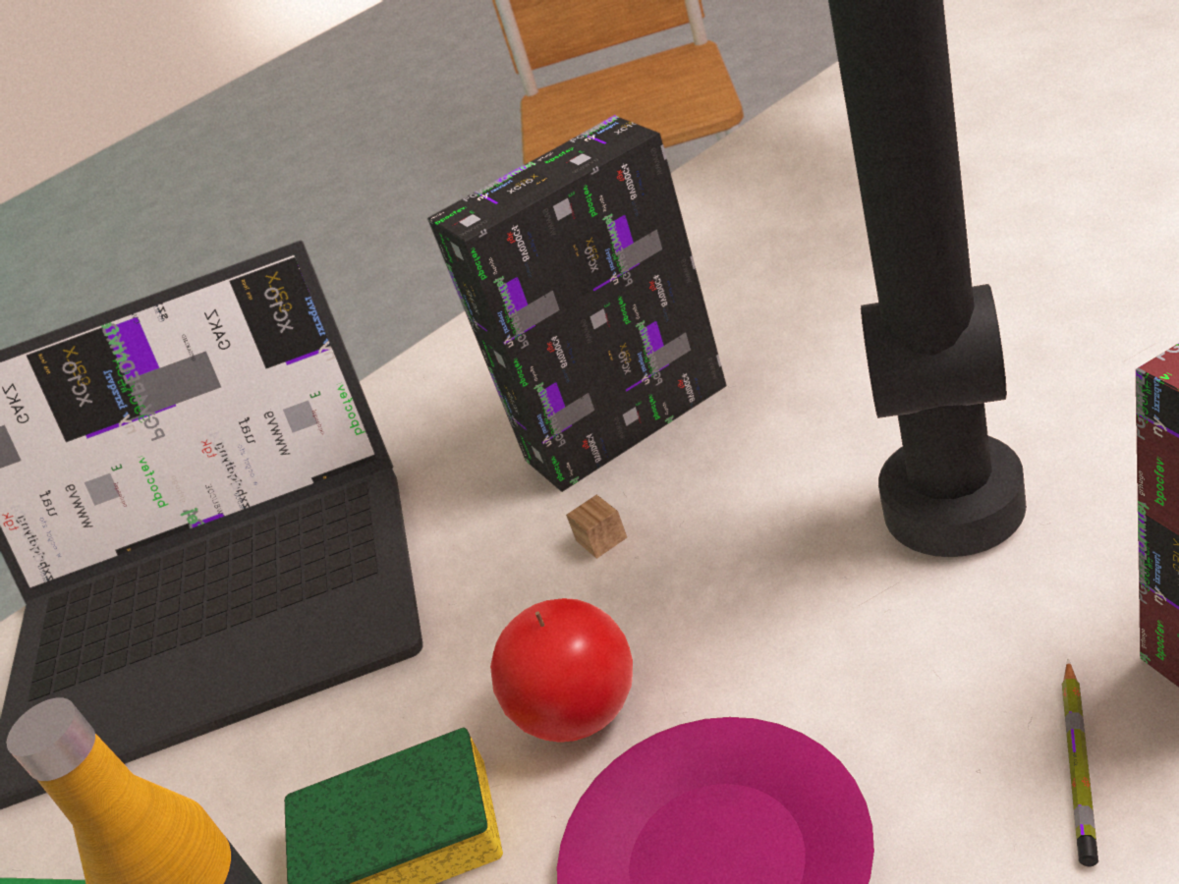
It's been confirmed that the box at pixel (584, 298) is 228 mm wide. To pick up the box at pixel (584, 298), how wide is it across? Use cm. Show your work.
Actual size ≈ 22.8 cm, as given
No estimate is needed, so the answer is 22.8 cm.
